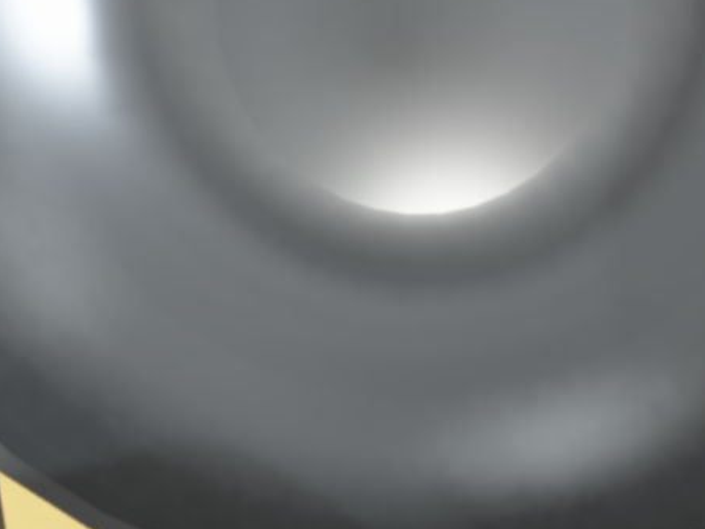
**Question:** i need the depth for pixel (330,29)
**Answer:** ~11.2 centimetres

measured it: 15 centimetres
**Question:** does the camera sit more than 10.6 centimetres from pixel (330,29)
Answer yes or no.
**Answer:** yes

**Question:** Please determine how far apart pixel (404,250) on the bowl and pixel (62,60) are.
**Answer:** ~7.6 centimetres

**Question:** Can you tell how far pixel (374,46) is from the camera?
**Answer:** ~15 centimetres

